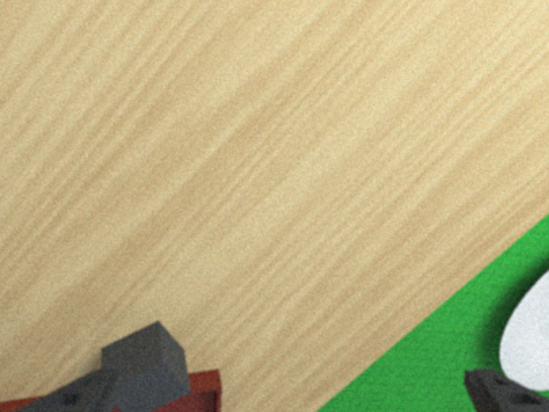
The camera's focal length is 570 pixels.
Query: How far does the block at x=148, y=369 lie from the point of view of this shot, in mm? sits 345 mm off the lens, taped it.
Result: The block at x=148, y=369 has a depth from the camera of 345 millimeters.
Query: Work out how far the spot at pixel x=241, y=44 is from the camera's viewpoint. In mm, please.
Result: The camera sees the spot at pixel x=241, y=44 at a depth of 277 millimeters.
